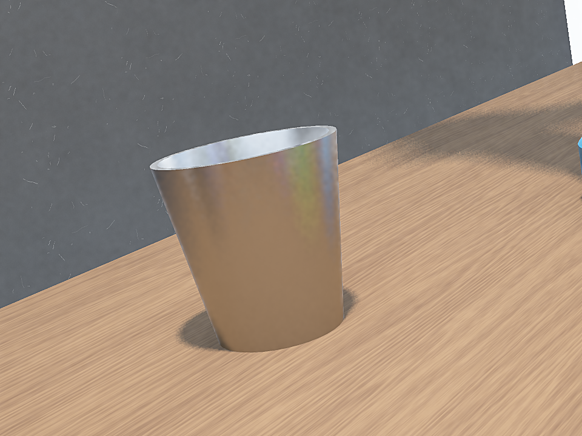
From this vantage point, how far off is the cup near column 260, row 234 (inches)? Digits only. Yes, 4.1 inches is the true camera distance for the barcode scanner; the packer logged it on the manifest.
13.6
